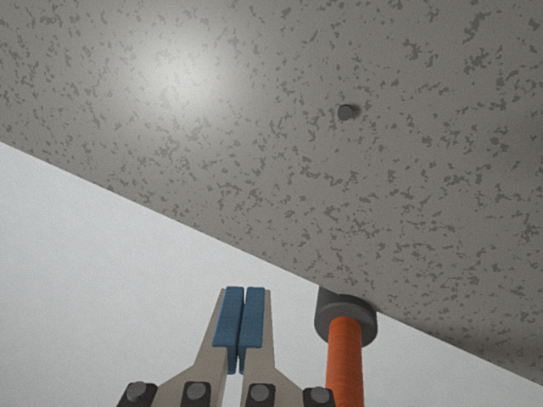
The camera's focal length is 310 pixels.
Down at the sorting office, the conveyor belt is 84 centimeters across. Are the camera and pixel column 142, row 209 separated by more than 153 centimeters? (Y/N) N.
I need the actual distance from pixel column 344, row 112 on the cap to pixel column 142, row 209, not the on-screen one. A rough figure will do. 117 centimeters.
